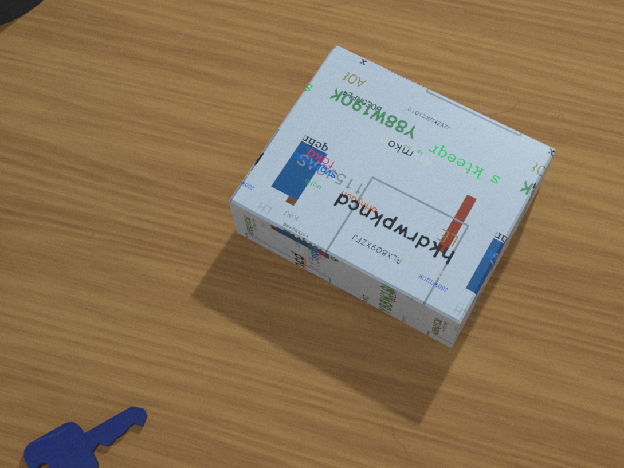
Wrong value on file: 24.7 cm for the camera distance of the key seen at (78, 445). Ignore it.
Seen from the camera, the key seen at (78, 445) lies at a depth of 31 cm.
